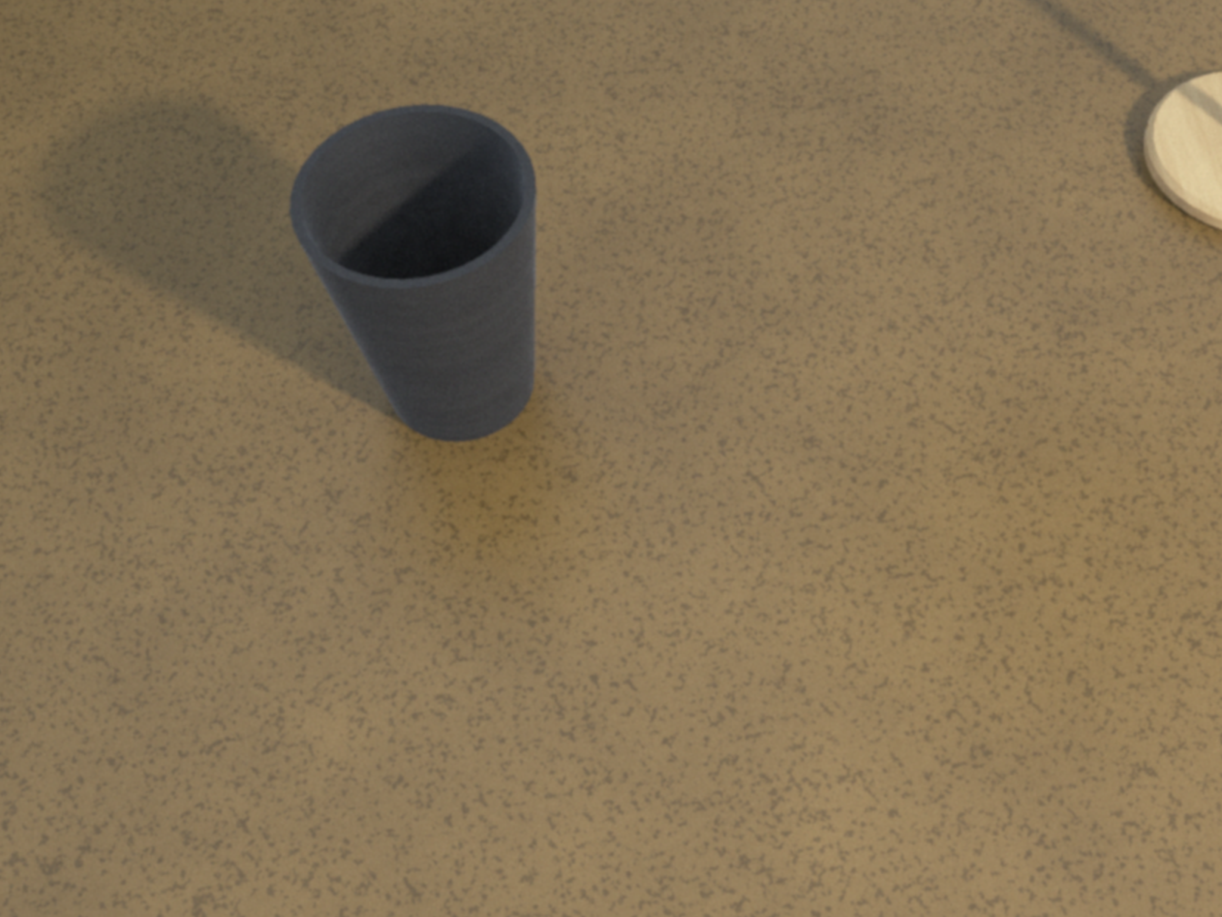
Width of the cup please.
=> about 6.1 cm
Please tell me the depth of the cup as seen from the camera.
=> about 44.7 cm
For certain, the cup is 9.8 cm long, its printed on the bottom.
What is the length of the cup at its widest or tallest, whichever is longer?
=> 9.8 cm
